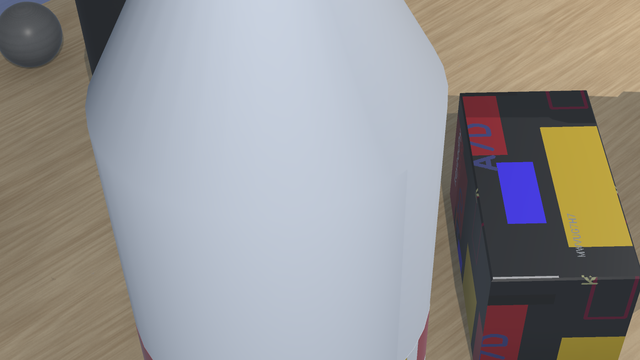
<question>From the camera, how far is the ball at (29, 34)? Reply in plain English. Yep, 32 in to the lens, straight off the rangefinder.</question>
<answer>You said it's 32 in.</answer>
